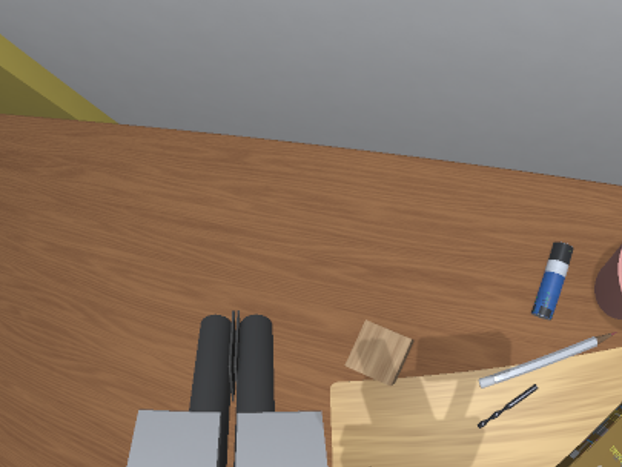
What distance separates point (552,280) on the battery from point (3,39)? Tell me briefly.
Around 127.3cm.

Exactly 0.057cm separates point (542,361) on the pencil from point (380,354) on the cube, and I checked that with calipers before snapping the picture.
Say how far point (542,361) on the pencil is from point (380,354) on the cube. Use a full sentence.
I think there's been a mix-up: it looks like 15.2cm, not 0.057cm.

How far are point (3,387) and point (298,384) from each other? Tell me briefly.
Around 40.7cm, point to point.

